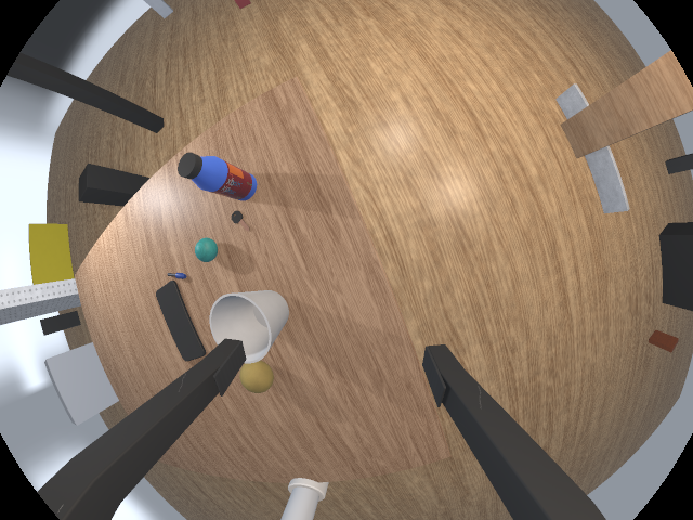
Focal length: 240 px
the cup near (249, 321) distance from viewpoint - 34.3 centimetres
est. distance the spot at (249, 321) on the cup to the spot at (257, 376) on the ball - 8.7 centimetres
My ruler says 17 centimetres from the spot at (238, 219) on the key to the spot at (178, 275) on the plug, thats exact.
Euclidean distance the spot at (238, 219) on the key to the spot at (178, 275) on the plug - 17 centimetres
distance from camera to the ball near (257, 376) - 31.9 centimetres
